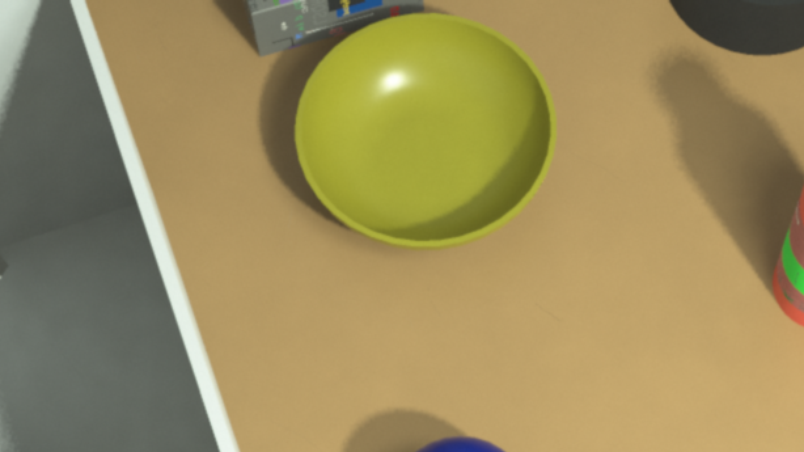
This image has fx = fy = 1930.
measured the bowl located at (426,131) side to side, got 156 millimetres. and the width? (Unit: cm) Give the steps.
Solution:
Physical size = 15.6 cm (from the question)
So the width is 15.6 cm.
